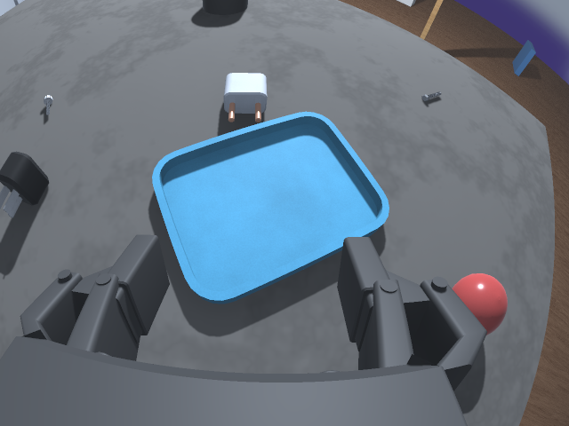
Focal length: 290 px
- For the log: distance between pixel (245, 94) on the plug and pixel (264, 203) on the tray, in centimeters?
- Close to 8.3 cm.
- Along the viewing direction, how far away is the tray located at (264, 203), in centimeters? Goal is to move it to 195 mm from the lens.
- Roughly 17.8 cm.
